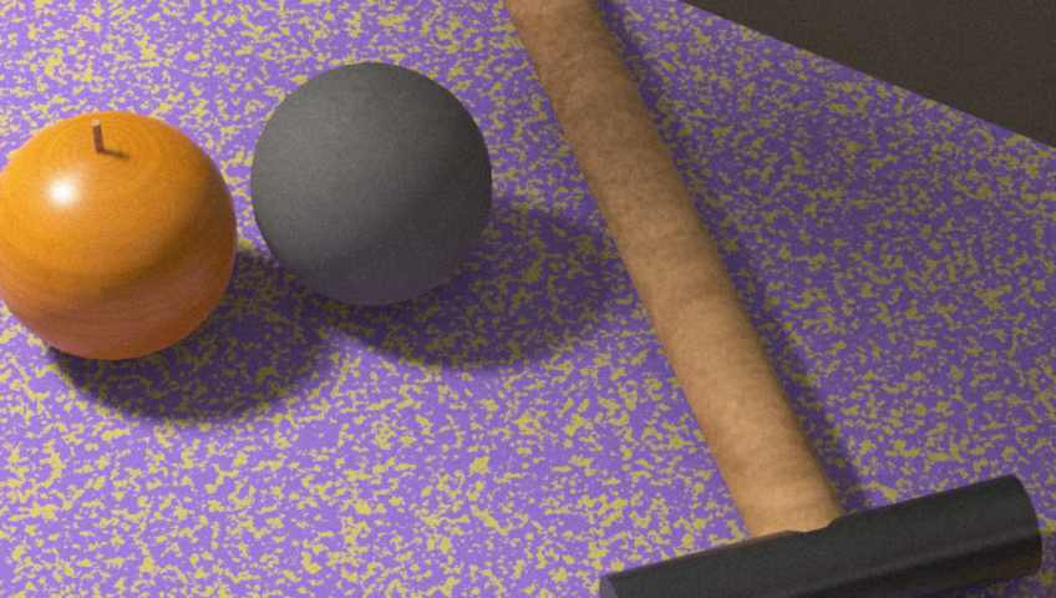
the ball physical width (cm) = 6.5
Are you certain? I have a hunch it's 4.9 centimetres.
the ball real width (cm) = 6.5
